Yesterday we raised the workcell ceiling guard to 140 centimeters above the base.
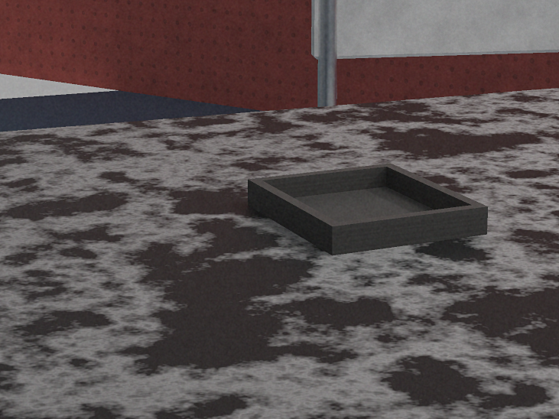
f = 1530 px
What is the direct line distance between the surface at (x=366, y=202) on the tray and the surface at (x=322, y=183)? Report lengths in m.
0.029
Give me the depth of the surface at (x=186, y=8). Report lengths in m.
5.068
